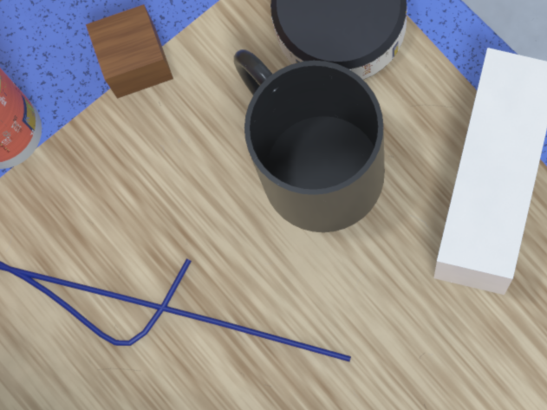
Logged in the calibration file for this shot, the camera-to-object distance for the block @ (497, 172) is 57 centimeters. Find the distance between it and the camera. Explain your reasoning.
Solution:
Distance = 57.0 cm (your figure)
So the depth is 57.0 cm.
